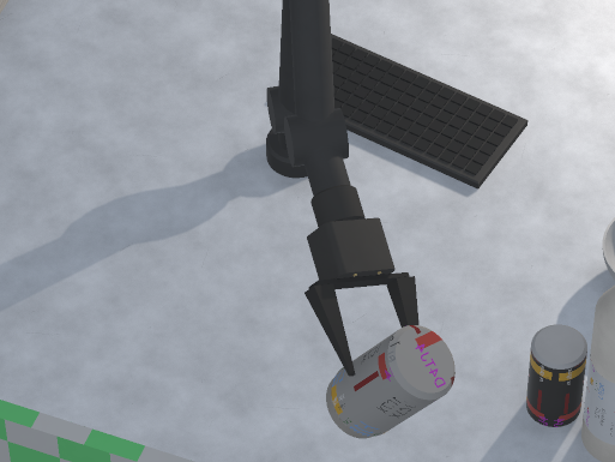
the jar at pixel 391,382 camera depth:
3.1 metres.
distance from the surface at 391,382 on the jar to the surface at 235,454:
0.3 metres.
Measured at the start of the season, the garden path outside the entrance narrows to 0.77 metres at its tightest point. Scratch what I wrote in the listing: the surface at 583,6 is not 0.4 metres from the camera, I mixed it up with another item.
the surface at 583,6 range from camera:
3.9 metres.
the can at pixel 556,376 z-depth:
3.3 metres.
